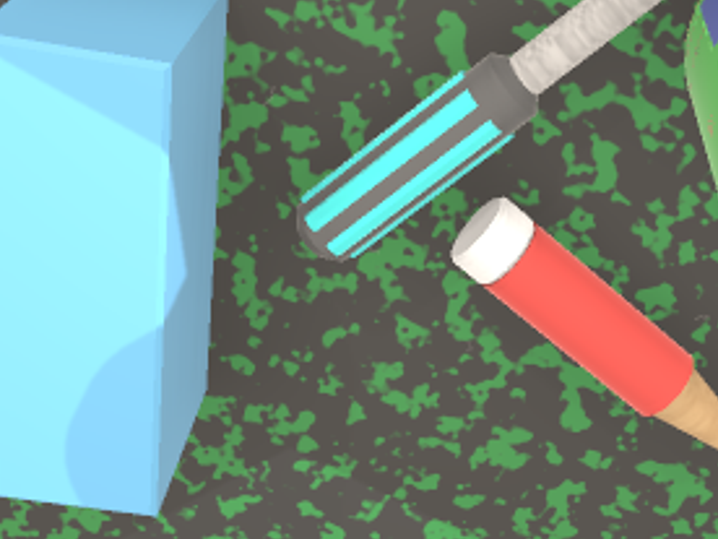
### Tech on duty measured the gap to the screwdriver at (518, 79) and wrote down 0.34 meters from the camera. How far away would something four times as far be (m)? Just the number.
1.36

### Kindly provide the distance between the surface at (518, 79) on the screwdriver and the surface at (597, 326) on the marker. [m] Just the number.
0.071

